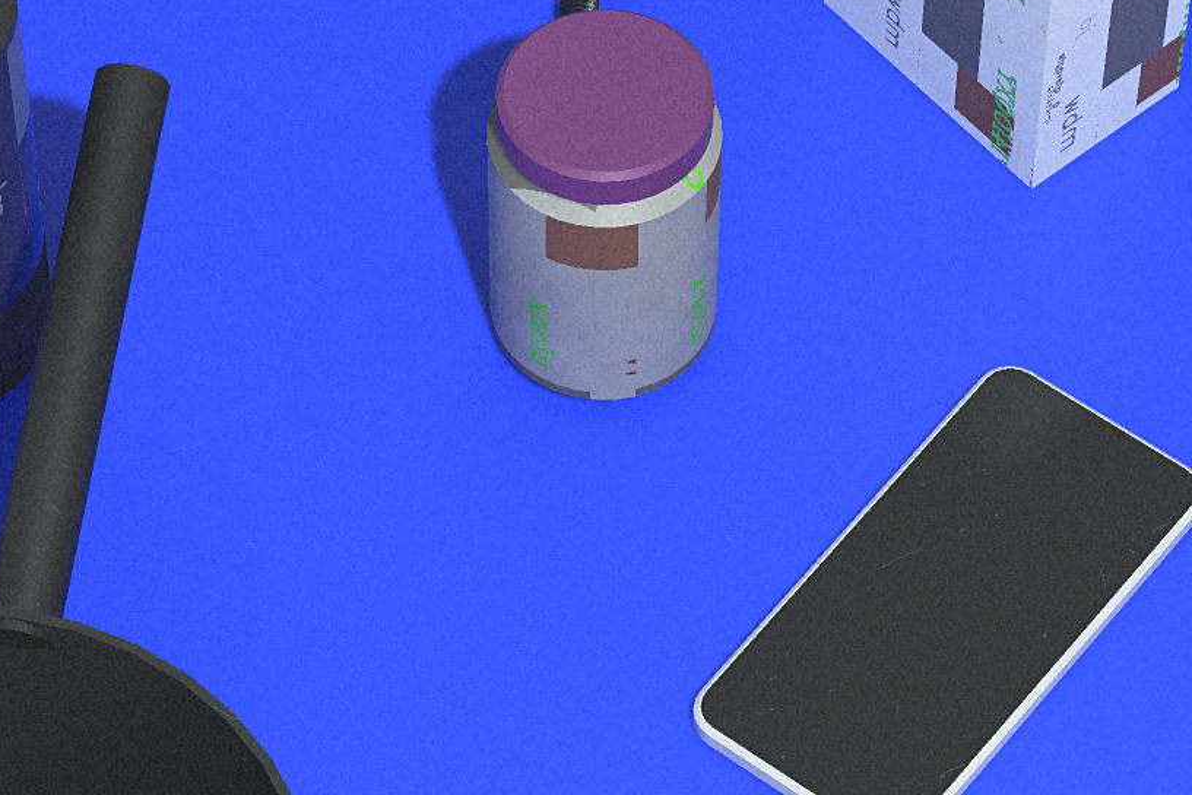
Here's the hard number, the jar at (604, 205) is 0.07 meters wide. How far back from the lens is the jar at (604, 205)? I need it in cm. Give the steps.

Real size = 7.0 cm (as stated)
Endpoints: (488, 204), (719, 204)
Size in the image = 719 − 488 = 231 px
Focal length ≈ 6030 px
Distance = focal length × real size ÷ size in the image = 6030 × 7.0 ÷ 231 = 182.7 cm
